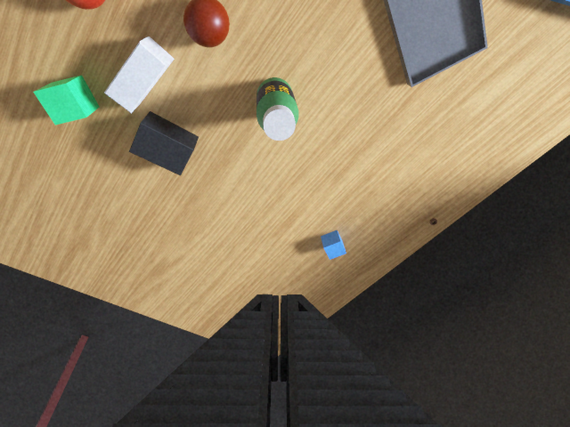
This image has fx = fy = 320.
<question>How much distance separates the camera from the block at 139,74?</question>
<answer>31.8 cm</answer>
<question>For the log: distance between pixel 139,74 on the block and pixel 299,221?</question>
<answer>27.8 cm</answer>
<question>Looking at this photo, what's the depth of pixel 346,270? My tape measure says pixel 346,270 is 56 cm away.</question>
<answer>56 cm</answer>
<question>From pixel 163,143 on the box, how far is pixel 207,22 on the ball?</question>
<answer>13.4 cm</answer>
